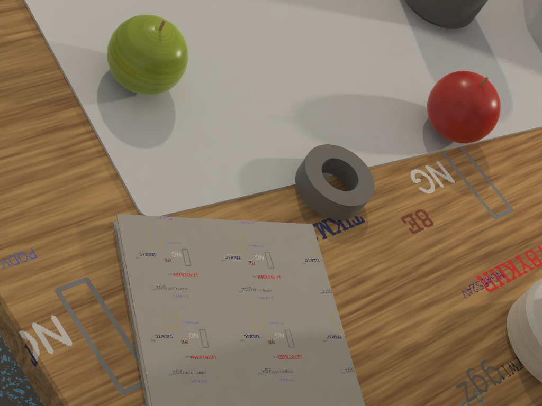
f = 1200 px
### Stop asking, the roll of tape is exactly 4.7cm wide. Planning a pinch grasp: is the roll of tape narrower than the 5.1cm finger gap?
yes

